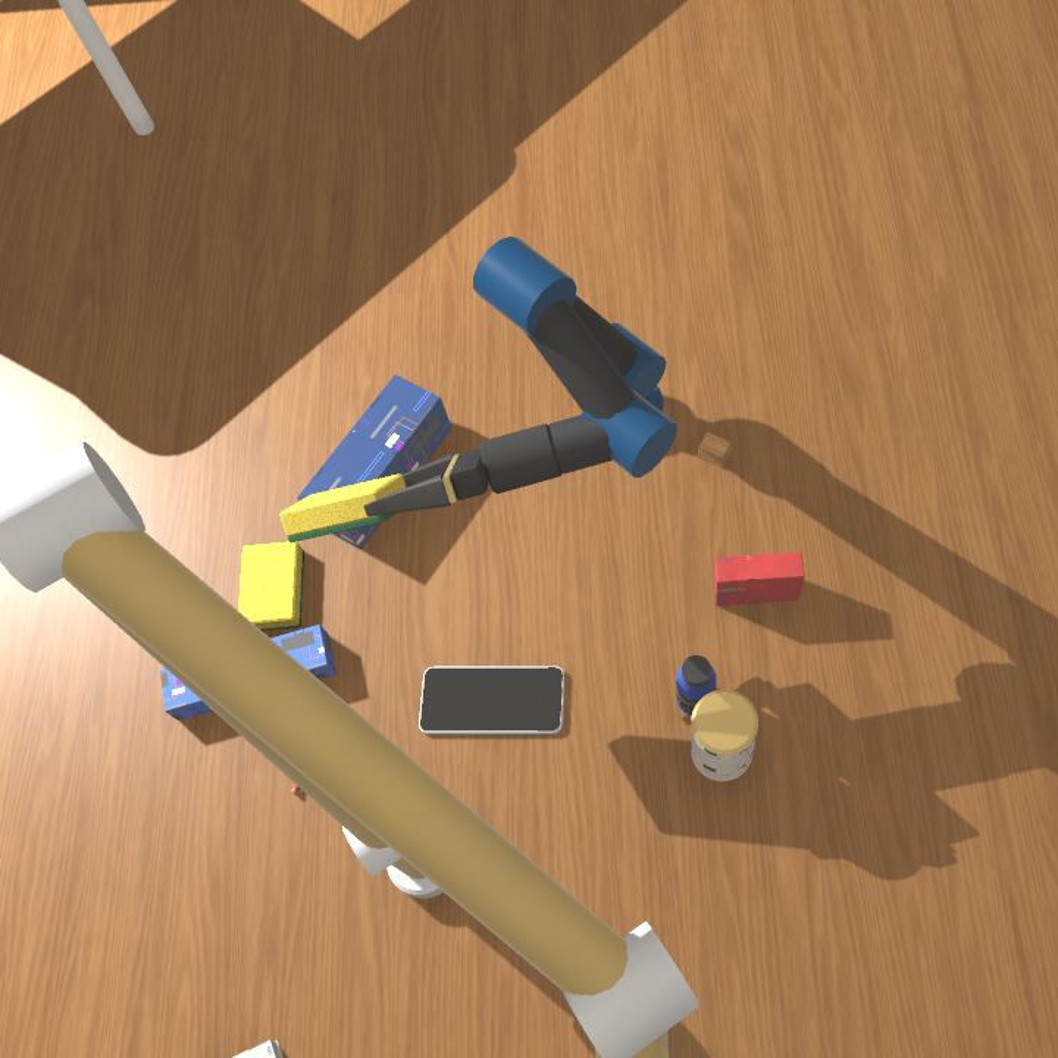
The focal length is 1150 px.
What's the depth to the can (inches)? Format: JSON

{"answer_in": 44.2}

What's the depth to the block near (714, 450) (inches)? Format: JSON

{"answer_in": 53.8}

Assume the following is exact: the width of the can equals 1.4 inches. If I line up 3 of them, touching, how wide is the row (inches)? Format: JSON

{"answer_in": 4.2}

